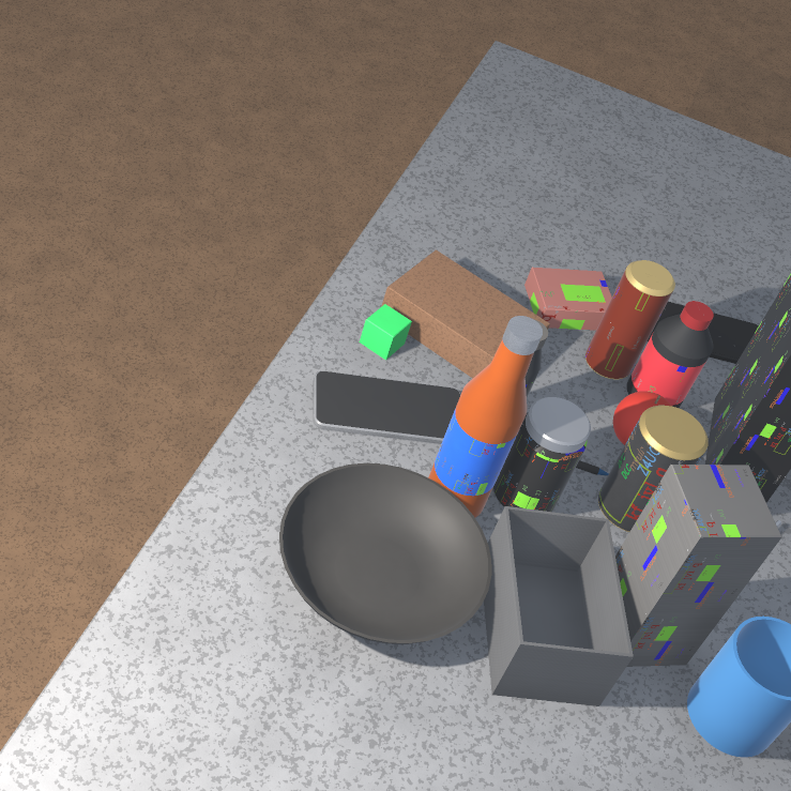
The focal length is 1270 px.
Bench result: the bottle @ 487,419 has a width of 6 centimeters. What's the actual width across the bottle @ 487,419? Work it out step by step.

Actual size = 6.0 cm, as given
So the width is 6.0 cm.
